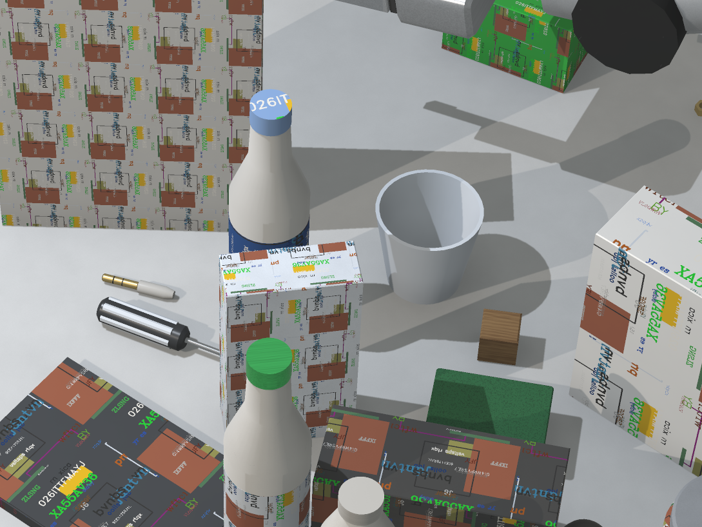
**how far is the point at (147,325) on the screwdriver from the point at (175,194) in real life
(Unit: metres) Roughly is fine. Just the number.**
0.1

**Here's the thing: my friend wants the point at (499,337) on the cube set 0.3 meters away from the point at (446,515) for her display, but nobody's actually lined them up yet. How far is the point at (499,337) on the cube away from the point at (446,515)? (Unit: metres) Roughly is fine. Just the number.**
0.2

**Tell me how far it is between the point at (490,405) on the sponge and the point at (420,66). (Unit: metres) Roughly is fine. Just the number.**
0.4

